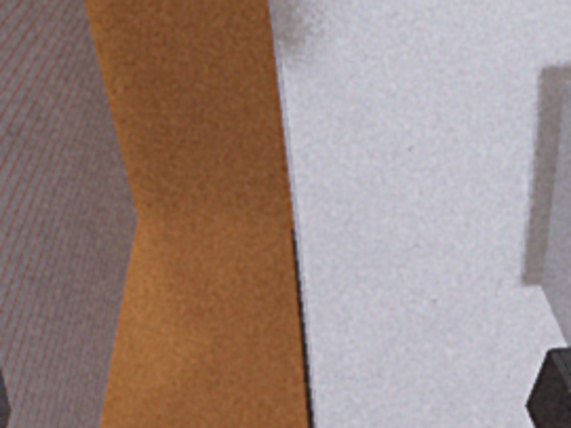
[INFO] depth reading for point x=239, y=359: 49.6in
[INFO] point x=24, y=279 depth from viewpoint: 23.2in
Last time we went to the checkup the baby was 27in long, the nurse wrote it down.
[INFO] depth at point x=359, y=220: 11.4in
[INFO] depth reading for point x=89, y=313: 30.3in
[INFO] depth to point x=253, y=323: 47.6in
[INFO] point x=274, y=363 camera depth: 50in
